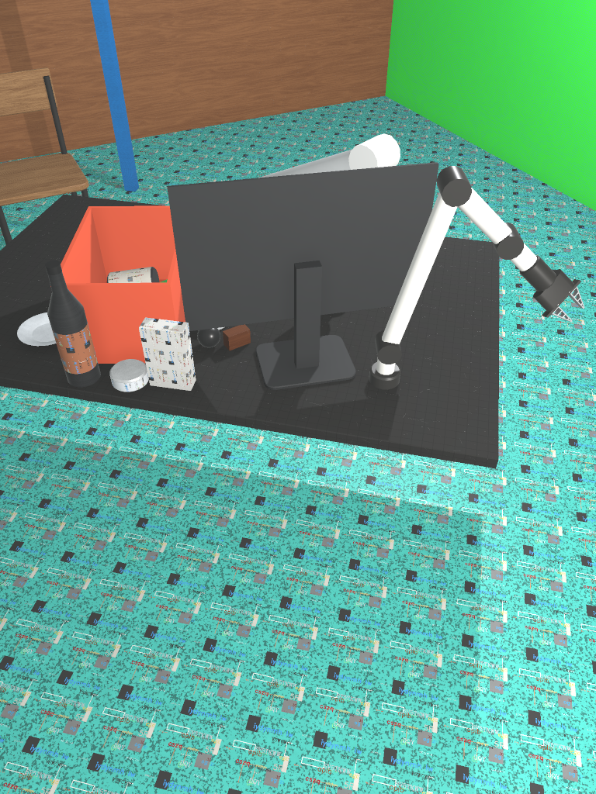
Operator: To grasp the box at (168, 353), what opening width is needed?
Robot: 0.11 m
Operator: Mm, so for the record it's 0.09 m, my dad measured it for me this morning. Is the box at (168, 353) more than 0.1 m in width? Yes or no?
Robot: no
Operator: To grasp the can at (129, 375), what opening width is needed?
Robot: 0.07 m
